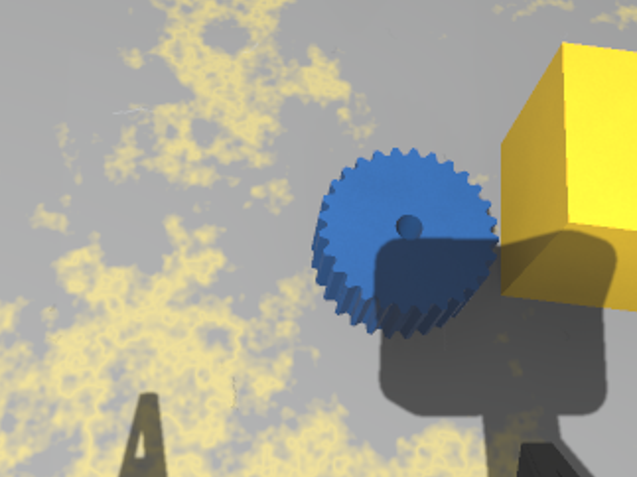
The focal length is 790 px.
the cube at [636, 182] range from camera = 7 in
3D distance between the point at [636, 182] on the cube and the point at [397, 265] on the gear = 2 in
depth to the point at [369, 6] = 10 in
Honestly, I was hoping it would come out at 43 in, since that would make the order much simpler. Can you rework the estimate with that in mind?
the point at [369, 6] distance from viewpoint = 10 in
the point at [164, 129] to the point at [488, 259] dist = 4 in
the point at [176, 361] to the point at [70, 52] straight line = 4 in
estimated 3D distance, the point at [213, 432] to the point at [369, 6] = 5 in
